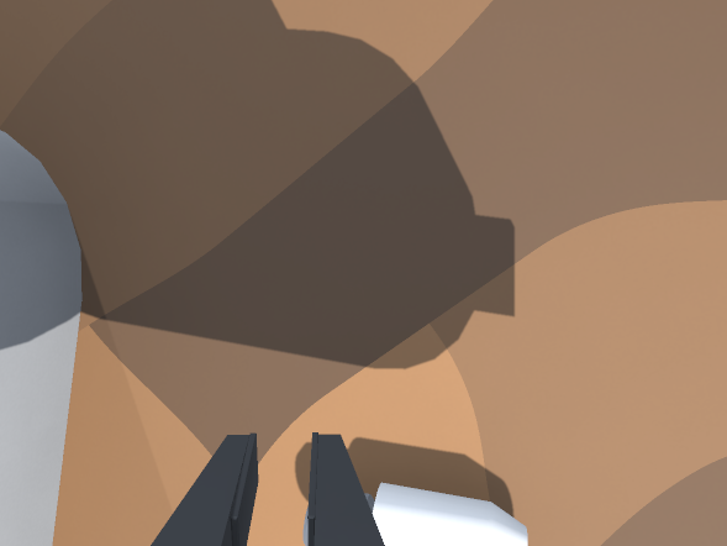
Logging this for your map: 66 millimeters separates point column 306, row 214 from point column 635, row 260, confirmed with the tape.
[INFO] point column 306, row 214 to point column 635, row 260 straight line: 66 millimeters.
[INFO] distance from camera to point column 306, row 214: 125 millimeters.
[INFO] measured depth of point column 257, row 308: 129 millimeters.
